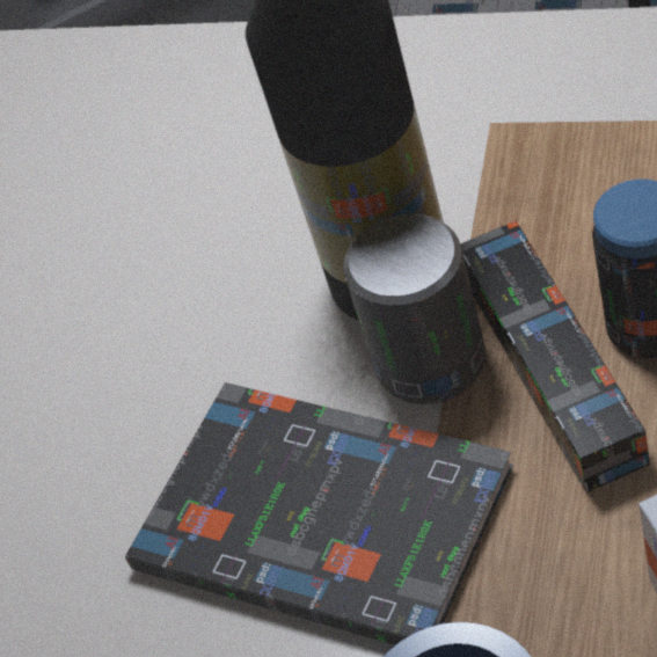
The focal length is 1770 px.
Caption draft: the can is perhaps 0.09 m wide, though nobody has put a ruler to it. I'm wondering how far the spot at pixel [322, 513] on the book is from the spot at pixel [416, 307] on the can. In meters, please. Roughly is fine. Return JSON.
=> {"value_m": 0.14}
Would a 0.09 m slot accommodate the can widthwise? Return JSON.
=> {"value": true}
